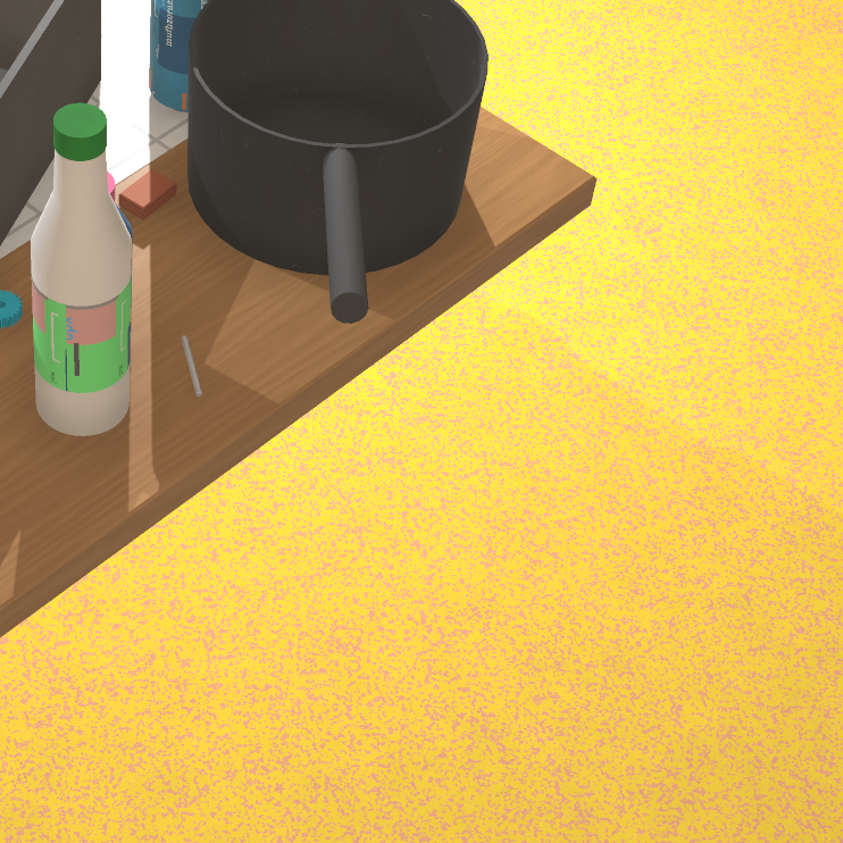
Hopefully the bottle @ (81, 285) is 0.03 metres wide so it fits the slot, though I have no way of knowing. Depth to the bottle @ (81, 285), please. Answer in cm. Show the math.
Physical span: about 5.8 cm
Edge pixels: (32, 269), (131, 269)
Apparent span = 131 - 32 = 99 px
Focal length: about 2100 px
Depth = focal length * physical span / apparent span = 2100 * 5.8 / 99 = 123.0 cm
